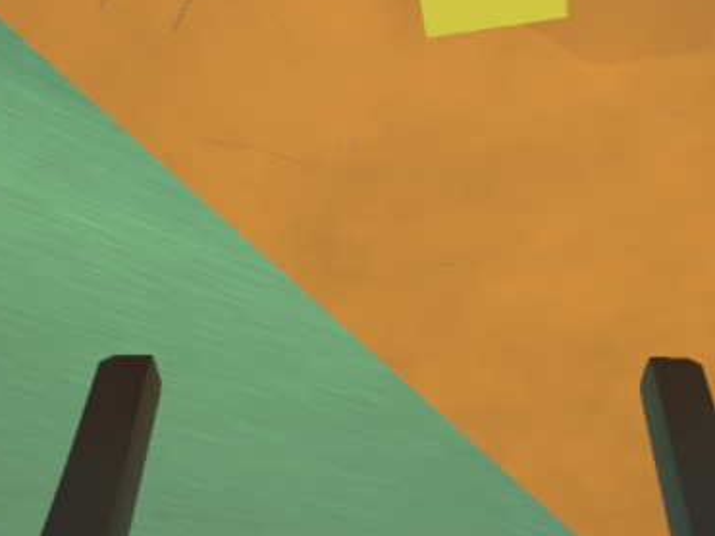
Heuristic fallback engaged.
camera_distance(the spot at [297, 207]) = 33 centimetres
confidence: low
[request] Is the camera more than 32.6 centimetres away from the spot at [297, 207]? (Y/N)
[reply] N.
